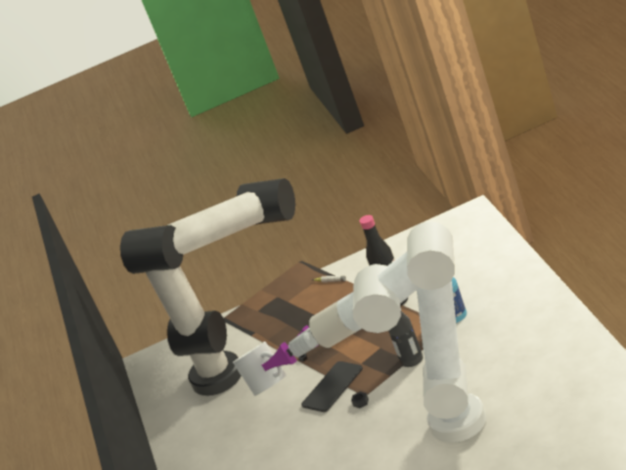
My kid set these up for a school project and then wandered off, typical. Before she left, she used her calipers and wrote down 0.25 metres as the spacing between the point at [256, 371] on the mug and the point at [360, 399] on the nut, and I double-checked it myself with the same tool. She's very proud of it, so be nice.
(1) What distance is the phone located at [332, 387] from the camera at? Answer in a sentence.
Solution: The distance between the lens and the phone located at [332, 387] is 2.46 metres.
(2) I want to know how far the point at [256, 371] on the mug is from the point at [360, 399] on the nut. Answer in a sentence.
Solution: The distance from the point at [256, 371] on the mug to the point at [360, 399] on the nut is 0.25 metres.
